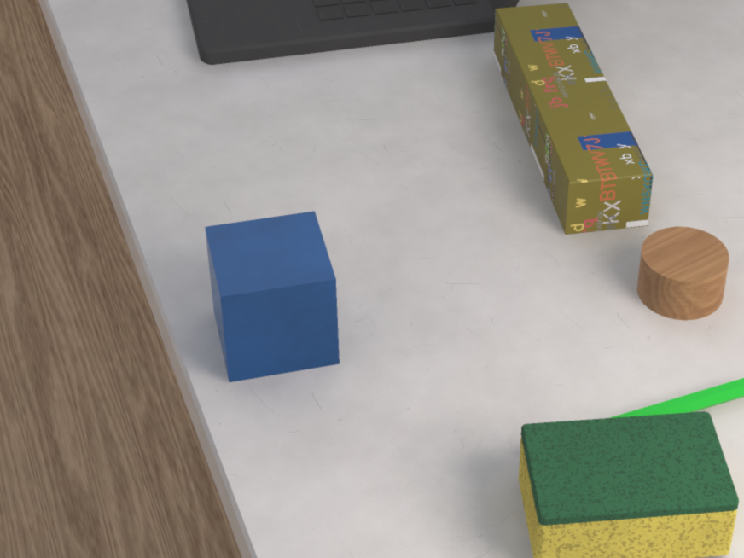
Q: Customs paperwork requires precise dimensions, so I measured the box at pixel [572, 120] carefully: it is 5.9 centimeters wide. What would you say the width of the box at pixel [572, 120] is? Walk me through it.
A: Physical size = 5.9 cm, as given
So the width is 5.9 cm.
